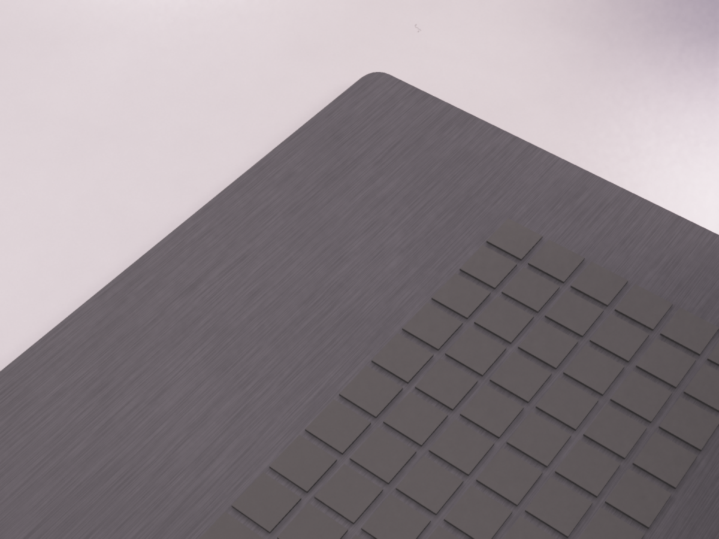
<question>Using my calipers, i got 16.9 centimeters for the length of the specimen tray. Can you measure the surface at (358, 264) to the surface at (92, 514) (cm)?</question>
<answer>14.1 centimeters.</answer>
